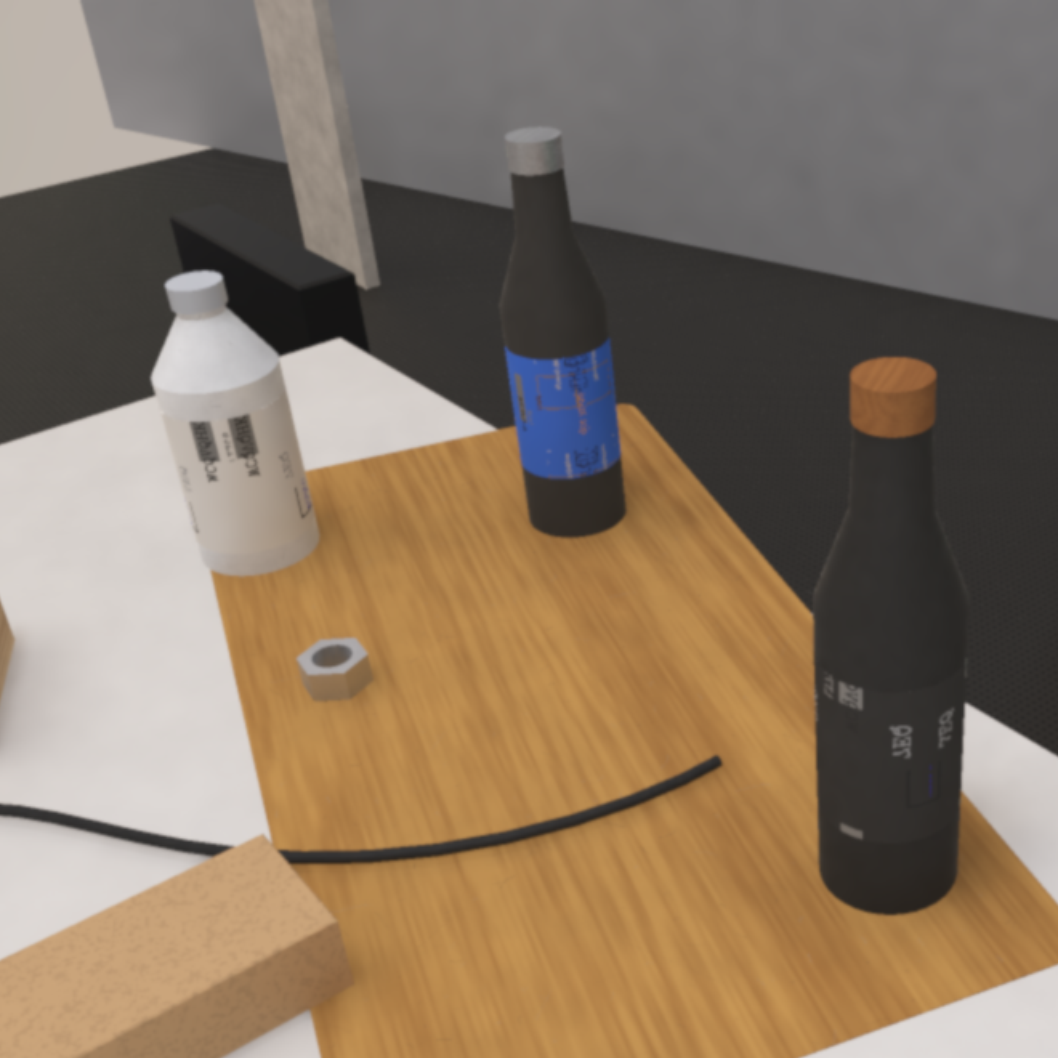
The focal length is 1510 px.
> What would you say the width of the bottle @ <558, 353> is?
5.7 centimeters.
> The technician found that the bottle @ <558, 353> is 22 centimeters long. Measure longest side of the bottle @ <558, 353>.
22 centimeters.
